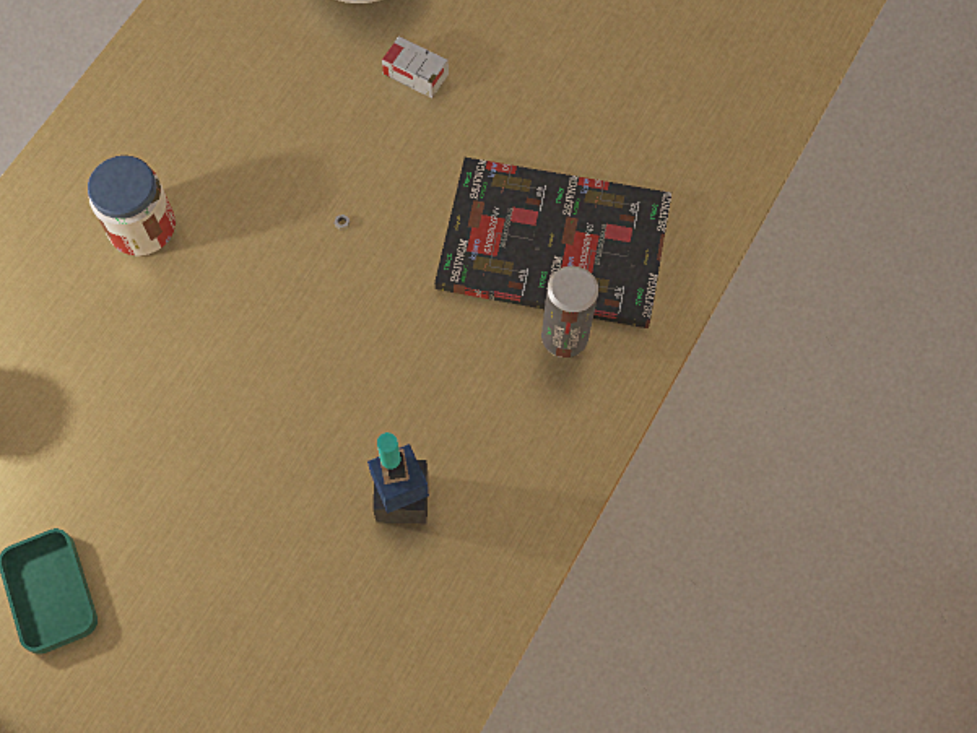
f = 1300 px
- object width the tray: 0.3 feet
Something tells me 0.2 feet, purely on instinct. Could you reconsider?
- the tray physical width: 0.3 feet
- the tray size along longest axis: 0.4 feet
